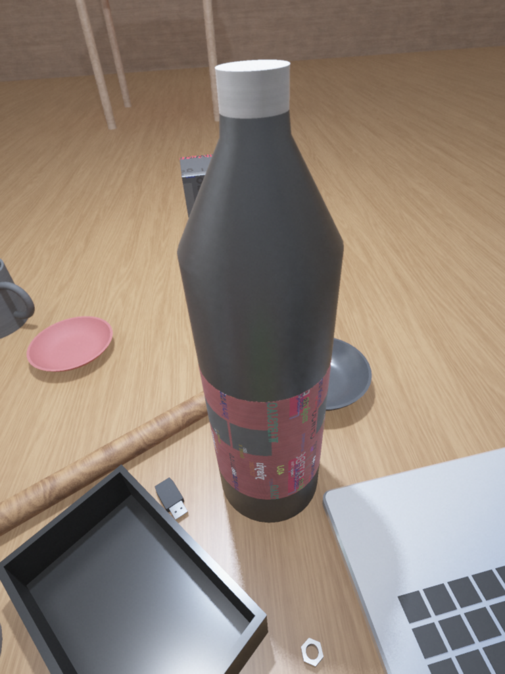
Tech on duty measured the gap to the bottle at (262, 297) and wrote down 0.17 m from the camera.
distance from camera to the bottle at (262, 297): 0.17 m.
